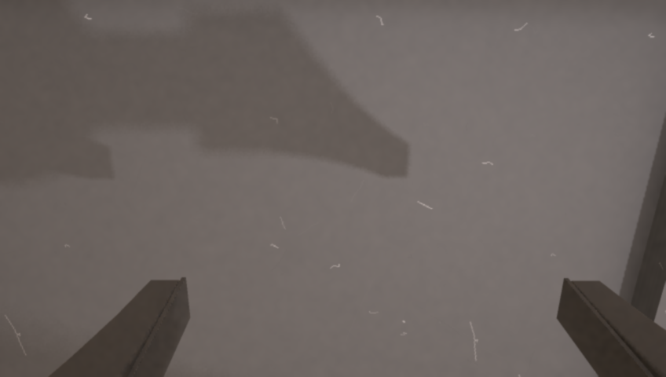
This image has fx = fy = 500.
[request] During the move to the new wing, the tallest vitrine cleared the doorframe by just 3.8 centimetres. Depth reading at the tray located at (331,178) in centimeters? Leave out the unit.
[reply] 16.8
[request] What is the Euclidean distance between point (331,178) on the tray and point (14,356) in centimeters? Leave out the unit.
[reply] 13.9
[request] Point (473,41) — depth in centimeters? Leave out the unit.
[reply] 15.4
